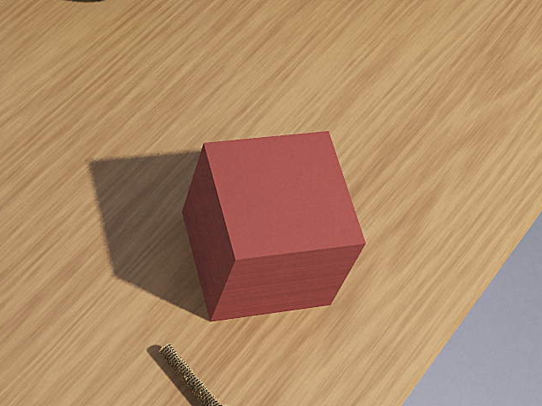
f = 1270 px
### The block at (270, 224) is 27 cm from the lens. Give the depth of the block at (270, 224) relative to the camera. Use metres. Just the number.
0.27

